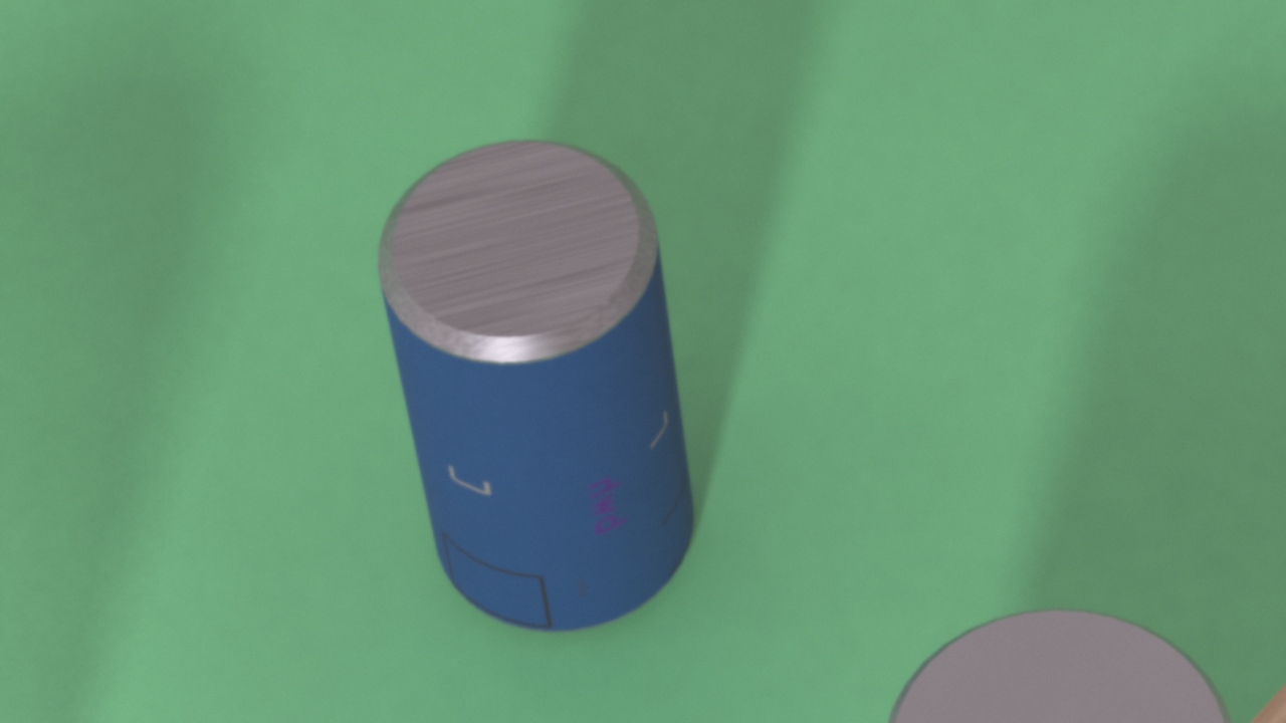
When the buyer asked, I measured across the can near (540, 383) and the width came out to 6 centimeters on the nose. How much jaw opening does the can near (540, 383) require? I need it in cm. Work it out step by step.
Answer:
Real size ≈ 6.0 cm (your figure)
No estimate is needed, so the answer is 6.0 cm.
